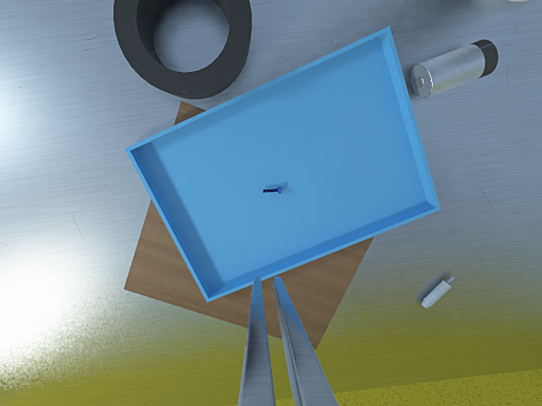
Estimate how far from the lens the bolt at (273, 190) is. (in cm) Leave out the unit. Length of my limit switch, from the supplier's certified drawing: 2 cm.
32.7

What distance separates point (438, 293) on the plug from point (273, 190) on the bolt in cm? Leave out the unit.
23.4

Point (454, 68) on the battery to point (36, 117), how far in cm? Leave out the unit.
40.7

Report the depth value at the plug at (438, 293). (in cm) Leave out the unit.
37.9

